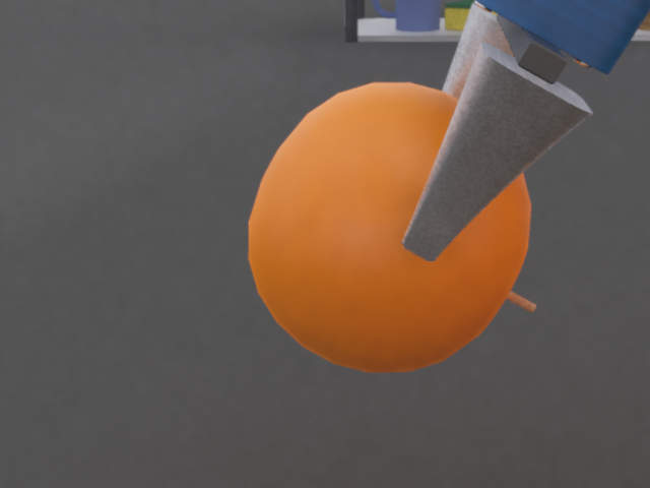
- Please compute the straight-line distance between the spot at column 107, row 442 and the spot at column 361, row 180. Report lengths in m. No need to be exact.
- 0.19 m
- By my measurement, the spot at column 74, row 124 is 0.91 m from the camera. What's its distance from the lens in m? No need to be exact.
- 0.91 m
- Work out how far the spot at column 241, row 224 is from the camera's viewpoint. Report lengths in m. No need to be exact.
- 0.62 m
